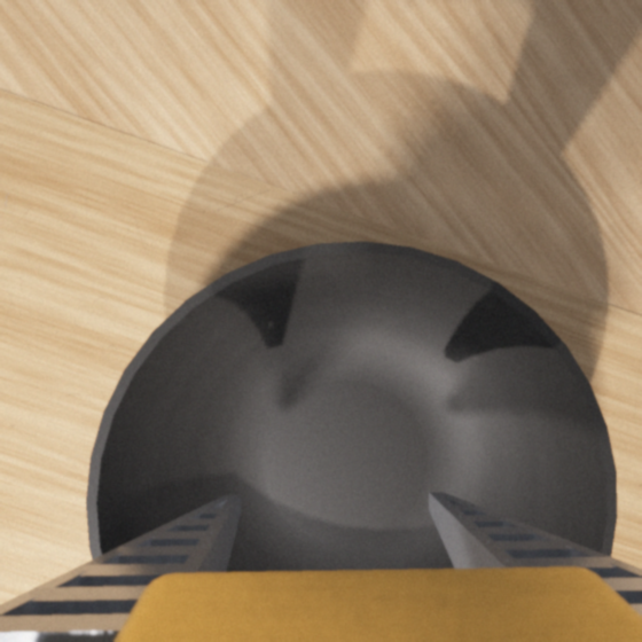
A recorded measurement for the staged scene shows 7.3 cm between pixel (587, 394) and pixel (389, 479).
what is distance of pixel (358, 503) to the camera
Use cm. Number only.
15.8
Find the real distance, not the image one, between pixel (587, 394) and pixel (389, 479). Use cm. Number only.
7.3
